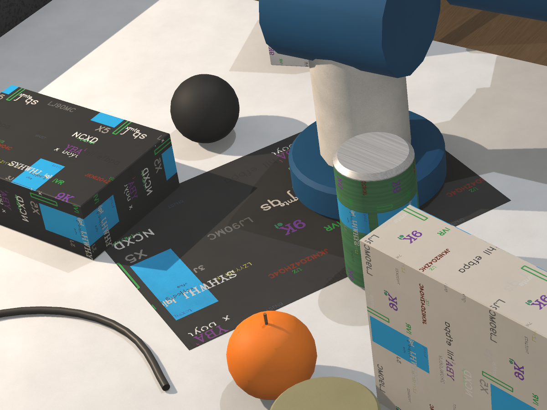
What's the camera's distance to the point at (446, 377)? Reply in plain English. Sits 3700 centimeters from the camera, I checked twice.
About 109.5 centimeters, going by the photo. Is 3700 centimeters a typo?
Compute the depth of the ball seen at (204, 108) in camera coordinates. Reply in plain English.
145.7 centimeters.
